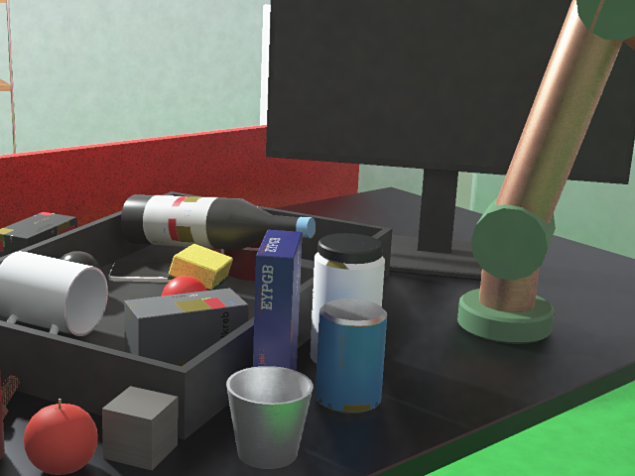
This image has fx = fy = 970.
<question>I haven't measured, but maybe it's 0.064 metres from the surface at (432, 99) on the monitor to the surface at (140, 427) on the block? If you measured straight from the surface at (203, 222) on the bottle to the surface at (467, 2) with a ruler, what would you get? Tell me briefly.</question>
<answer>About 0.518 metres, straight-line.</answer>
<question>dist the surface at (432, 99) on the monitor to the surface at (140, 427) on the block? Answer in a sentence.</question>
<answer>They're about 0.8 metres apart.</answer>
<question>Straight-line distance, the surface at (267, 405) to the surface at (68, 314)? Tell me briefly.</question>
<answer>Around 0.438 metres.</answer>
